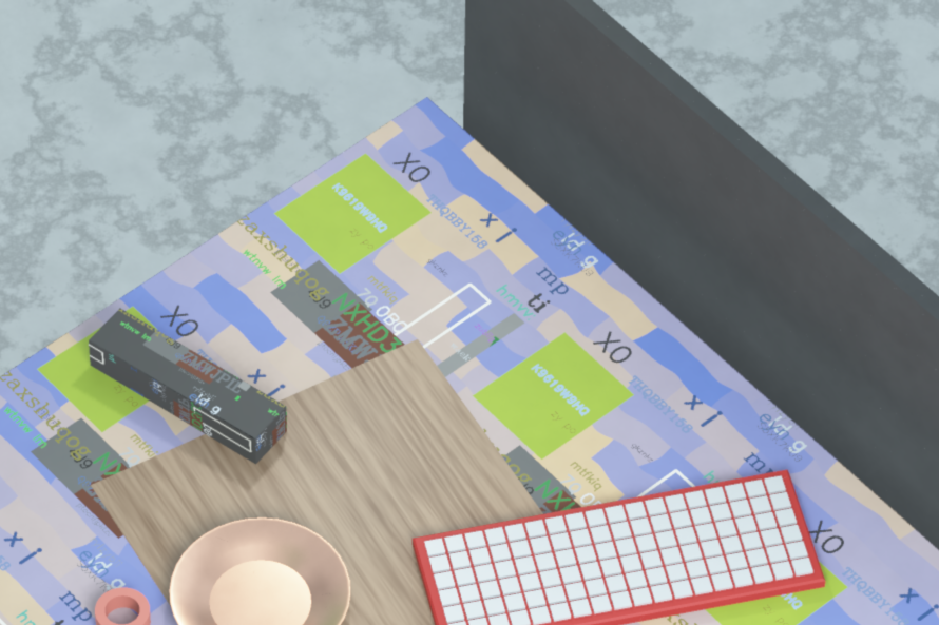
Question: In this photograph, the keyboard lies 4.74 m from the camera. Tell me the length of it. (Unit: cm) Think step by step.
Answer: Depth = 474.0 cm, as given
Edges: (427, 598), (807, 527)
Apparent size = √((807 − 427)² + (598 − 527)²) = 387 px
Focal length ≈ 5170 px
Physical size = depth × apparent size ÷ focal length = 474.0 × 387 ÷ 5170 = 35.5 cm
